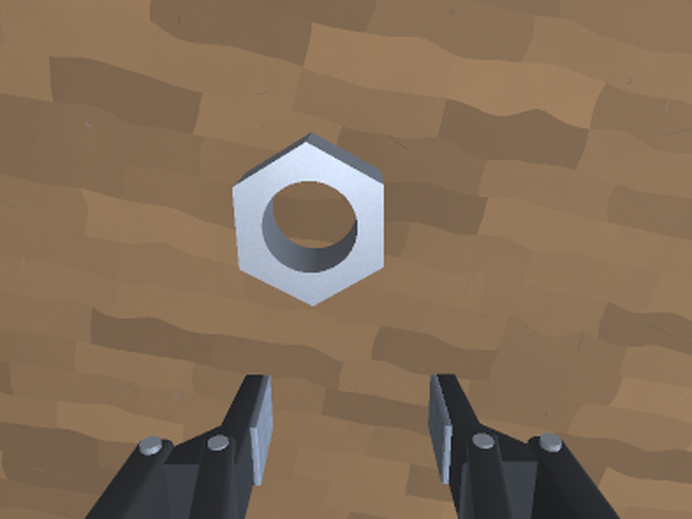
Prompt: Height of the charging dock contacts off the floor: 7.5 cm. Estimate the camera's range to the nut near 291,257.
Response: 15.3 cm

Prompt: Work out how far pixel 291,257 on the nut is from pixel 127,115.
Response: 6.1 cm

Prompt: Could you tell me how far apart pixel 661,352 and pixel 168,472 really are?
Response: 15.2 cm

